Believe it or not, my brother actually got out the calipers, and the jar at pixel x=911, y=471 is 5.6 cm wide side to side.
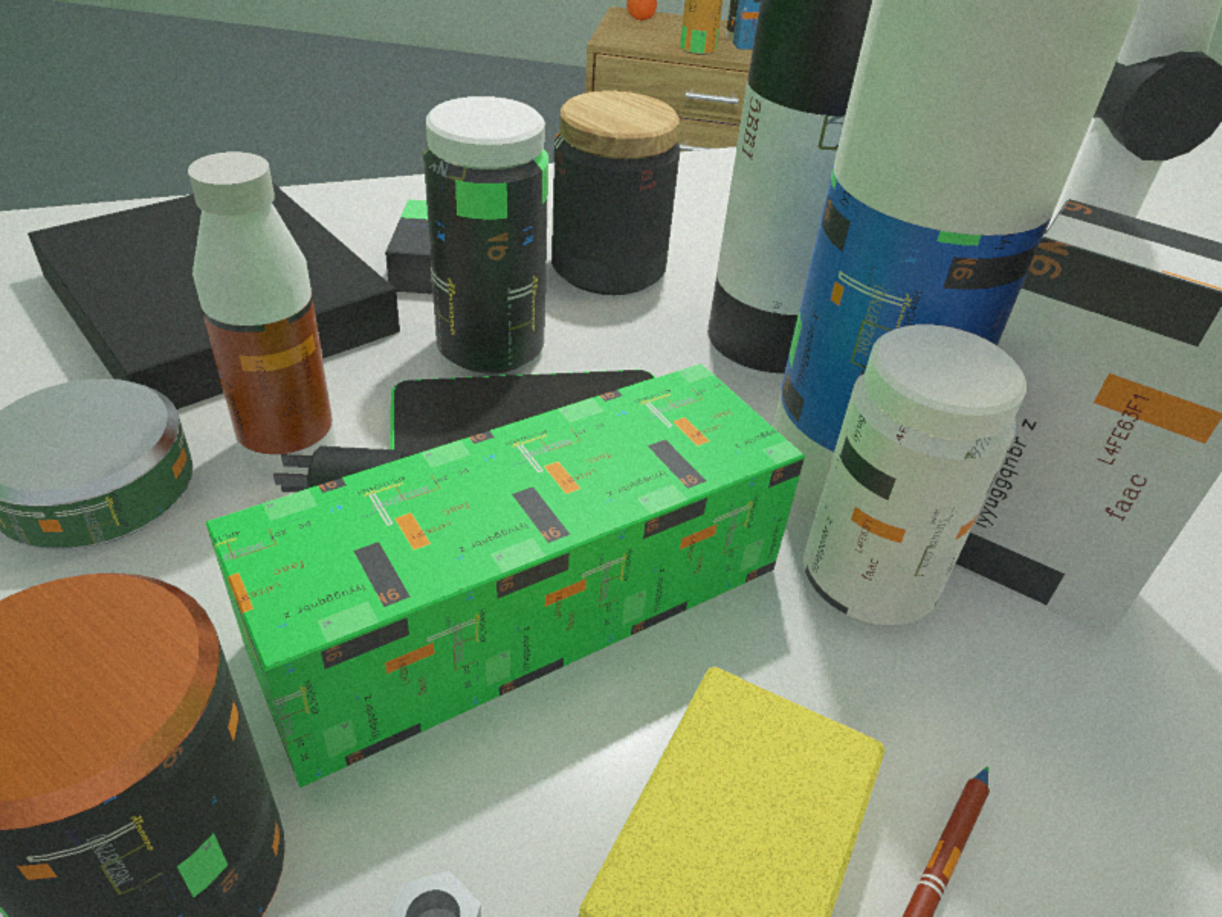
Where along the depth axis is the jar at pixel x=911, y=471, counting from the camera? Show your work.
Real size: about 5.6 cm (given)
Opposite edges: (837, 440), (979, 506)
Size in pixels = sqrt((979 - 837)^2 + (506 - 440)^2) = 157 px
Focal length: about 920 px
Depth = focal length * real size / size in pixels = 920 * 5.6 / 157 = 32.8 cm
